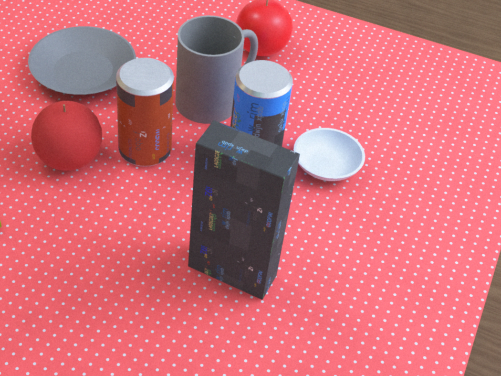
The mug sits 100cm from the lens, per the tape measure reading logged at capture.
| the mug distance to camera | 100cm |
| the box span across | 9cm |
